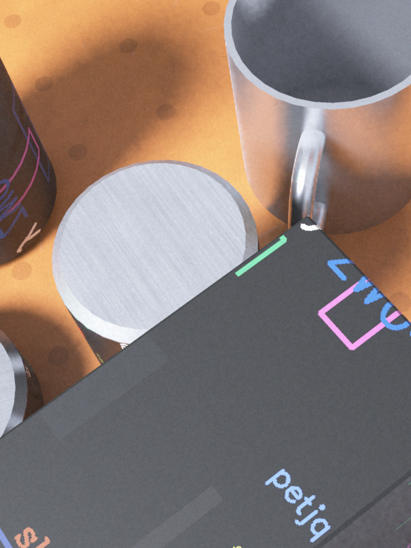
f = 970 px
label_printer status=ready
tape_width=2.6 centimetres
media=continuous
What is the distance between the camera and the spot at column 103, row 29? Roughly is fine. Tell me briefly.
The camera is 53 centimetres from the spot at column 103, row 29.
